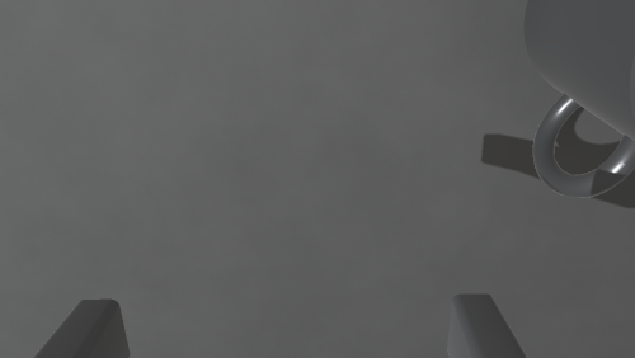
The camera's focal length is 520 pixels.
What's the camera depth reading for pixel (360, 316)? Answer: ~13.6 inches.
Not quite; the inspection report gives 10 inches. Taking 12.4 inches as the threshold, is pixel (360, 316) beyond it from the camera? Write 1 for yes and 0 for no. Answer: 0
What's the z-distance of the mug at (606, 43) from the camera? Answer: ~5.3 inches.
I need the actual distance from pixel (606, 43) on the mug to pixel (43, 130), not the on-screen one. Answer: ~8.1 inches.
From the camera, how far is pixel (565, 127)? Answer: ~8.3 inches.
